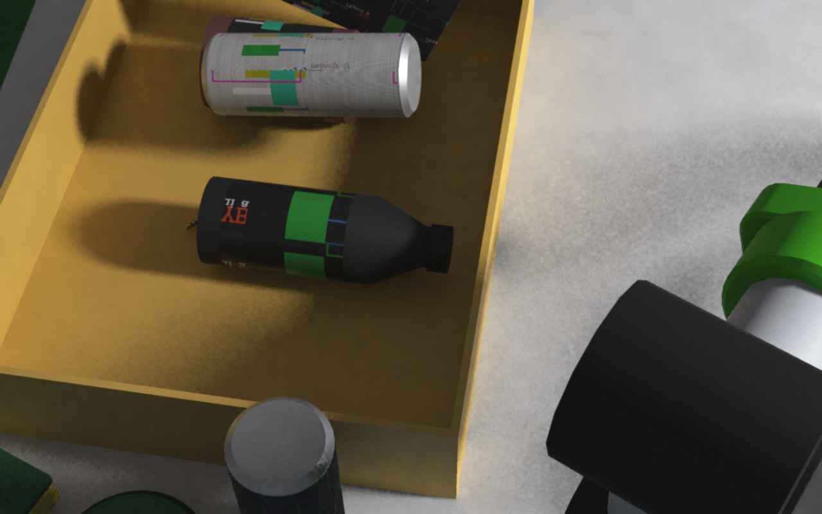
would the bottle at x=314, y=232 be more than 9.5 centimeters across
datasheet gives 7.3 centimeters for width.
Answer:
no
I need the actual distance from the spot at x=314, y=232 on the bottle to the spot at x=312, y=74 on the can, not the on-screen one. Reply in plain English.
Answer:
It comes to 13.2 centimeters.
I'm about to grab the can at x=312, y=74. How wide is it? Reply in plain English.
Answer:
6.9 centimeters wide.
